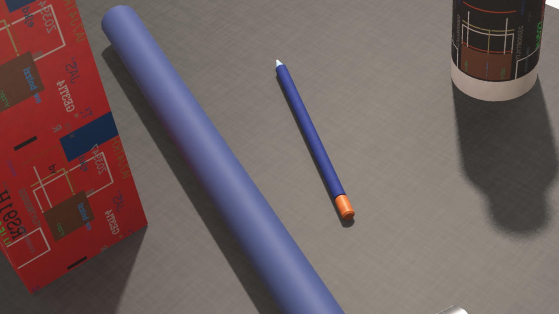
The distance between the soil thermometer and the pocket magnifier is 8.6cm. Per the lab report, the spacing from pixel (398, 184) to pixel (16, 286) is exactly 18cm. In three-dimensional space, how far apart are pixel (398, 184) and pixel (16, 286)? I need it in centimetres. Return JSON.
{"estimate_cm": 18}
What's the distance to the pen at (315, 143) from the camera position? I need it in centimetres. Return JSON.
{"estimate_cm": 45.5}
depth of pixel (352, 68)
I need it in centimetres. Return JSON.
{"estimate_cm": 49.9}
